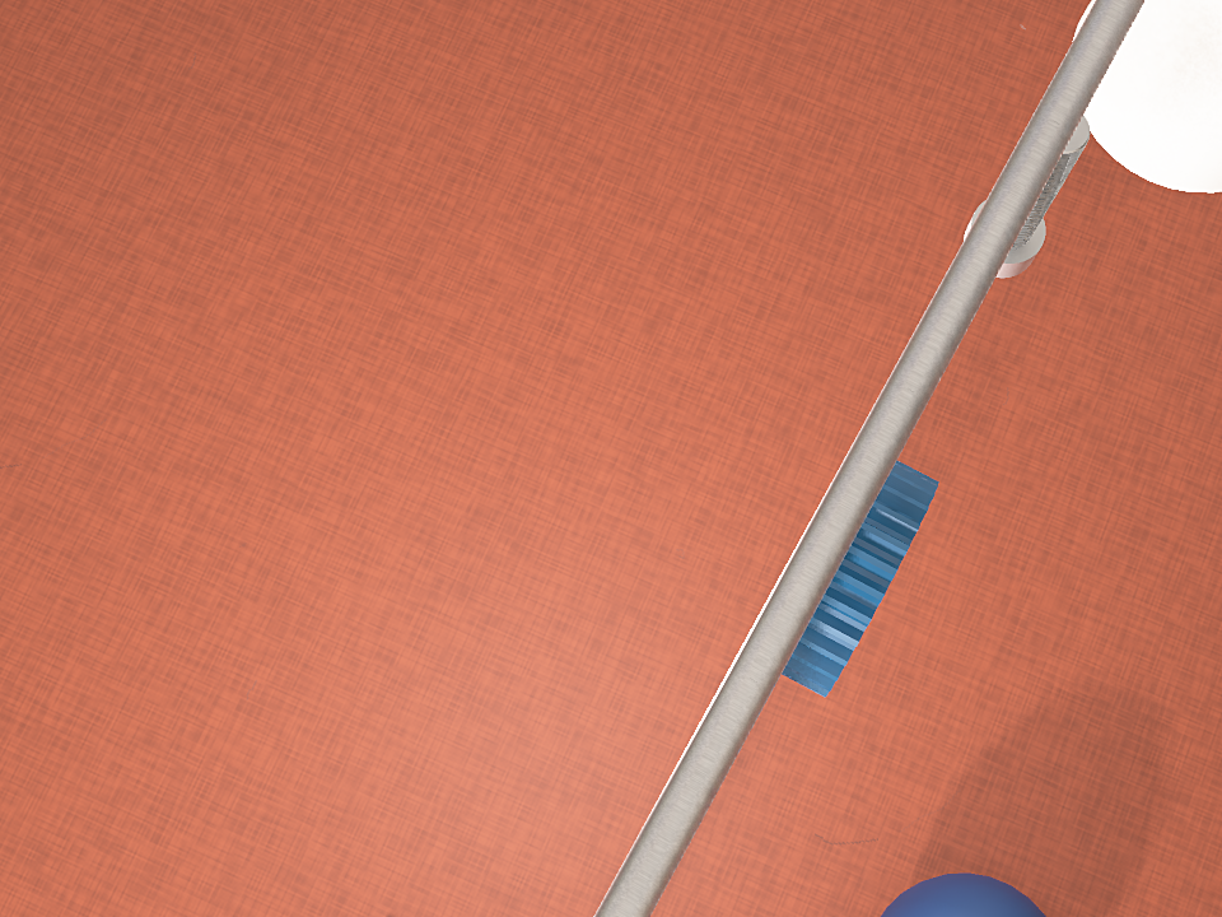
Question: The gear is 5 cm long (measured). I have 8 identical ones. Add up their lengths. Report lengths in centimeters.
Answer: 40 cm

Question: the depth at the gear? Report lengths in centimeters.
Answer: 38.7 cm

